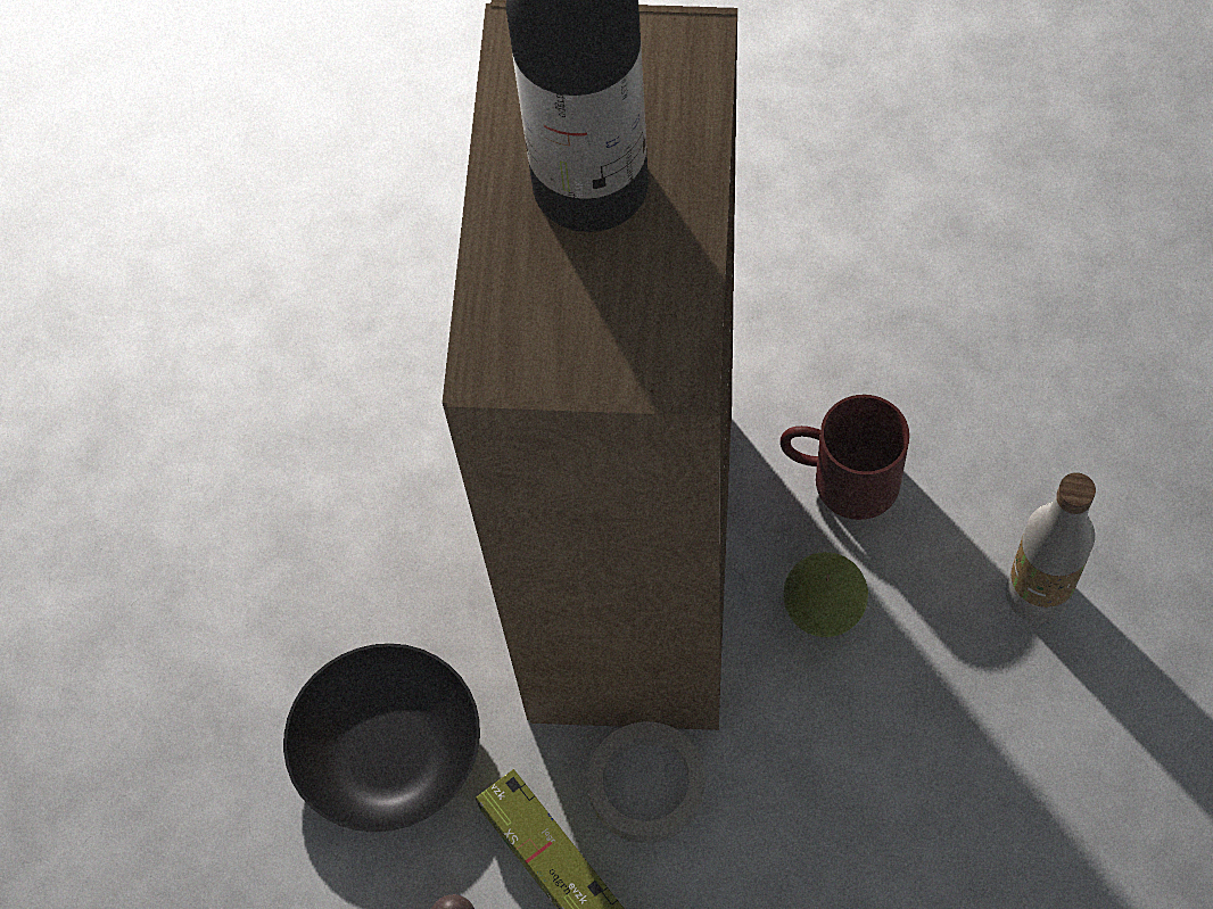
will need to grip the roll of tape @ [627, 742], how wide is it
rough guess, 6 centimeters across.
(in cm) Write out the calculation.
Depth ~ 178.9 cm
Edge pixels: (587, 782), (704, 782)
Apparent size = 704 - 587 = 117 px
Focal length ~ 2050 px
Actual size = depth * apparent size / focal length = 178.9 * 117 / 2050 = 10.2 cm
